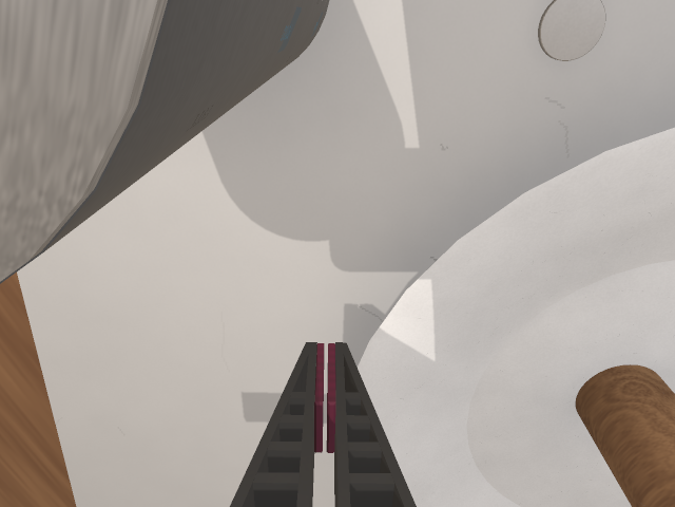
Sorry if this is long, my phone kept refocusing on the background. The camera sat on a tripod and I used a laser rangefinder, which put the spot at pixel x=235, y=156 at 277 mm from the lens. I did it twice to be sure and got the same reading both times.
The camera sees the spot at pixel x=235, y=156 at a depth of 277 mm.
